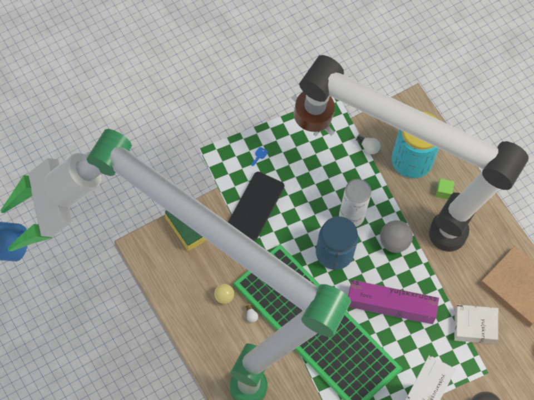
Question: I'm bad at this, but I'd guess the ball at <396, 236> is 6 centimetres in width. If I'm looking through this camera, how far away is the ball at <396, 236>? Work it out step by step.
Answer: Real size ~ 6.6 cm
Edge pixels: (381, 243), (410, 229)
Apparent size = sqrt((410 - 381)**2 + (243 - 229)**2) = 32 px
Focal length ~ 1370 px
Depth = focal length * real size / apparent size = 1370 * 6.6 / 32 = 282.6 cm
